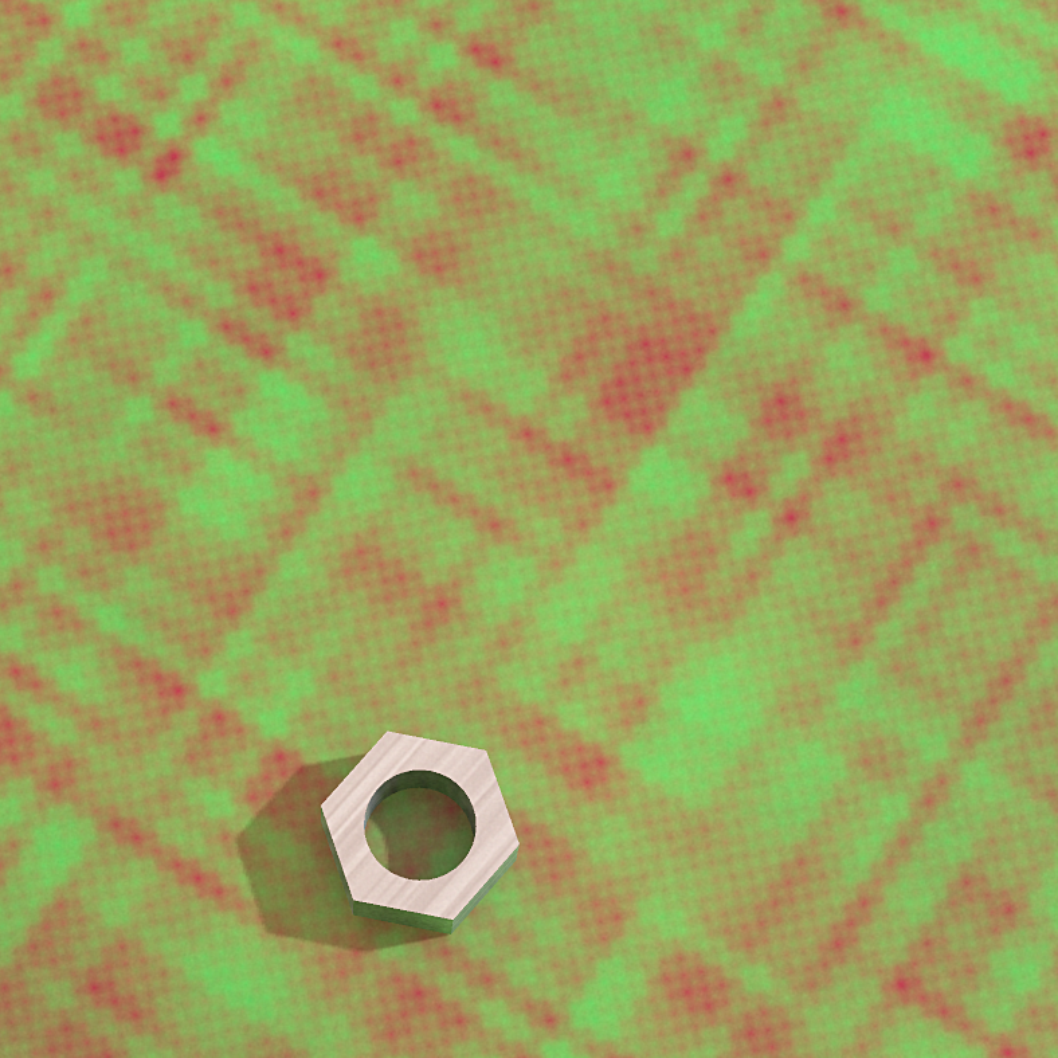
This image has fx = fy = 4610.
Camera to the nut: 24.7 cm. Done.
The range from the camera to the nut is 24.7 cm.
